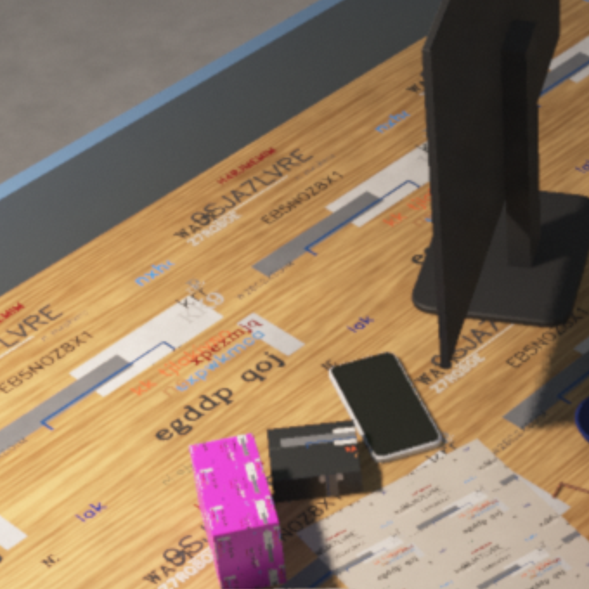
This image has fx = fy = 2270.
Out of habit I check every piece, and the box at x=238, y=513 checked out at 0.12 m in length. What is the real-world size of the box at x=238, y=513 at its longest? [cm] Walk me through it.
Physical size = 12.0 cm (your figure)
So the length is 12.0 cm.
